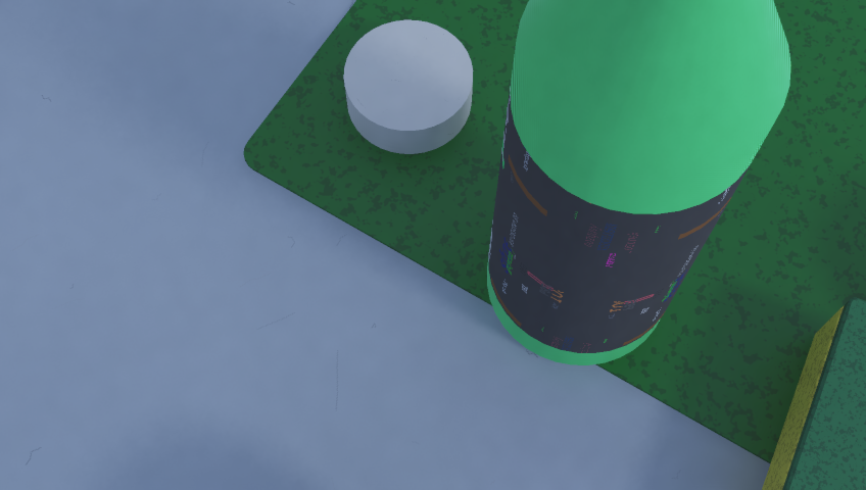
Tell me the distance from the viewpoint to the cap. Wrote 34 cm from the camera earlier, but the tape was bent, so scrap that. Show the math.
Actual size ≈ 5.0 cm
Opposite edges: (345, 87), (472, 87)
Size in pixels = 472 − 345 = 127 px
Focal length ≈ 1100 px
Depth = focal length × actual size / size in pixels = 1100 × 5.0 / 127 = 43.3 cm
